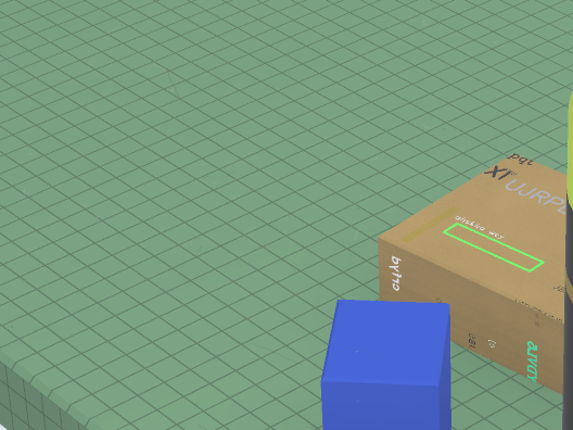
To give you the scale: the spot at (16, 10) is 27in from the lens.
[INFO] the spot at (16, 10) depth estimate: 27in
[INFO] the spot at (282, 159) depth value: 24in
